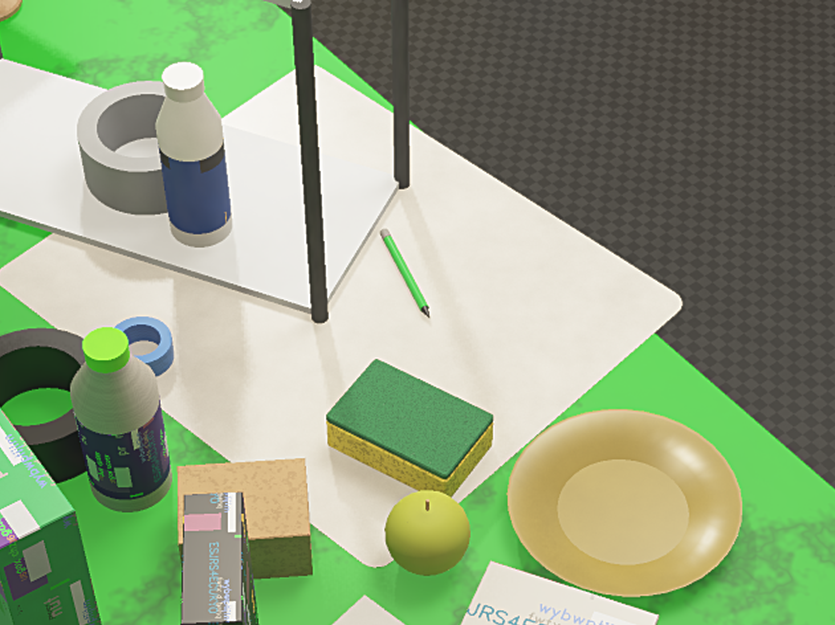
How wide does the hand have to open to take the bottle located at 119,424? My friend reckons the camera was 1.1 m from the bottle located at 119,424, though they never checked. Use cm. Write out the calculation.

Depth ~ 134.2 cm
Edges: (77, 428), (160, 410)
Span in the image = sqrt((160 - 77)**2 + (428 - 410)**2) = 85 px
Focal length ~ 1950 px
Actual span = depth * span in the image / focal length = 134.2 * 85 / 1950 = 5.8 cm
